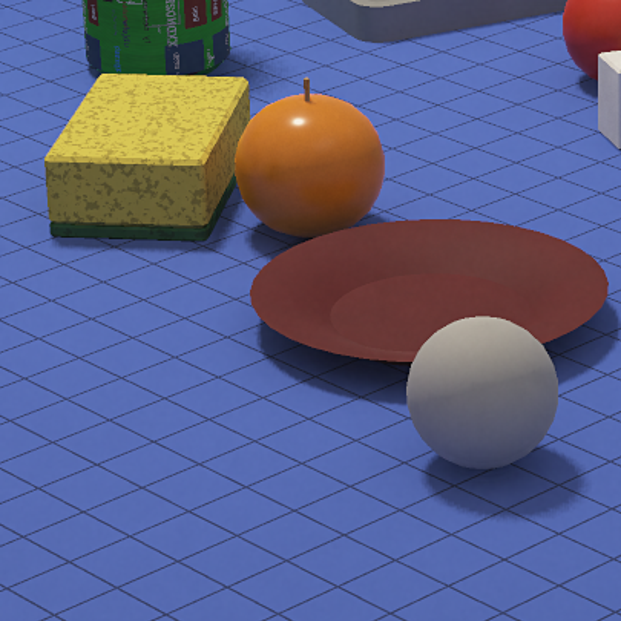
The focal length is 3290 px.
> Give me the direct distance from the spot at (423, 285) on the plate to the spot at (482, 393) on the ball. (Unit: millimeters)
188 millimeters
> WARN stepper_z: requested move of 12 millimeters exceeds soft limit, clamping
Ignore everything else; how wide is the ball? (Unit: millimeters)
55 millimeters
